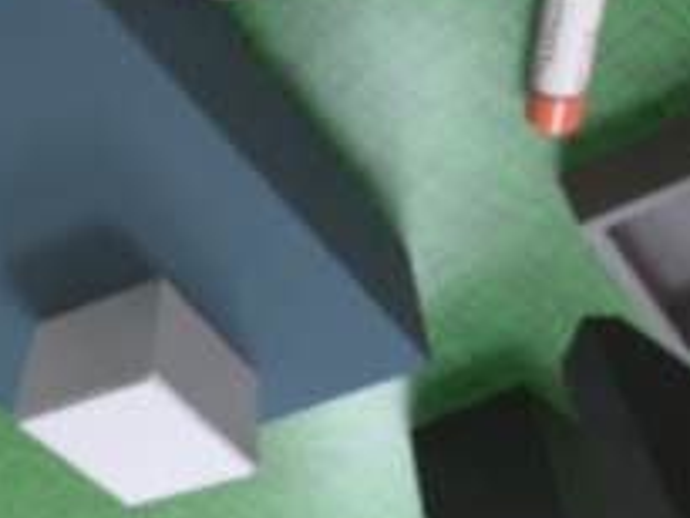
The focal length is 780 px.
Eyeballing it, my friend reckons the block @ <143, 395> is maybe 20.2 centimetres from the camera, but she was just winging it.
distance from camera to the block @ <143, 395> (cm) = 19
